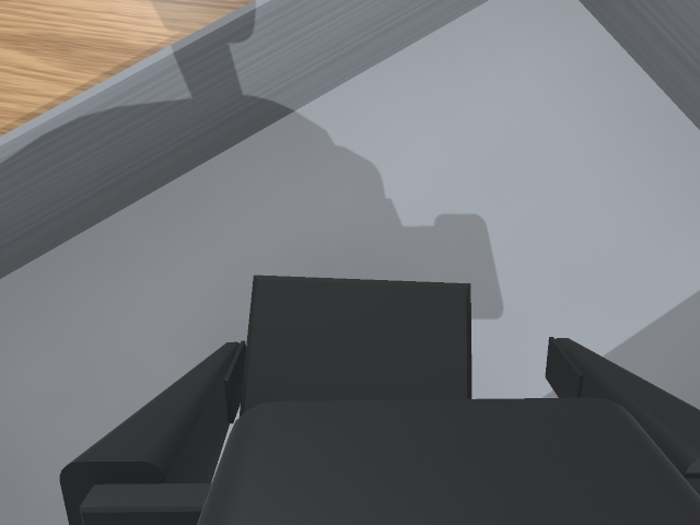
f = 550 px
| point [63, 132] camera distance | 15 centimetres. |
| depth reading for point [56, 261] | 19 centimetres. |
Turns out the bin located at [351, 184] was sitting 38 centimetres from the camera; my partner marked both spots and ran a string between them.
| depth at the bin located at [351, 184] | 38 centimetres. |
